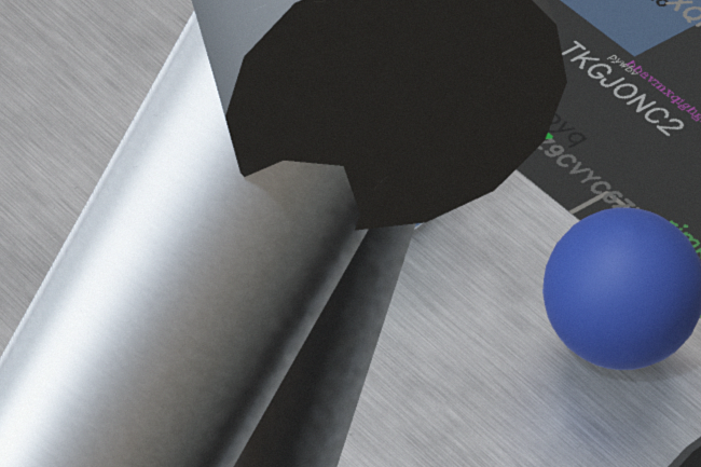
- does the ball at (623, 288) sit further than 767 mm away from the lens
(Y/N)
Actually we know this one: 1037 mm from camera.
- Y.
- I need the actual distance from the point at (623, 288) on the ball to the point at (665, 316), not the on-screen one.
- 15 mm
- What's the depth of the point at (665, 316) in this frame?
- That's 1041 mm.
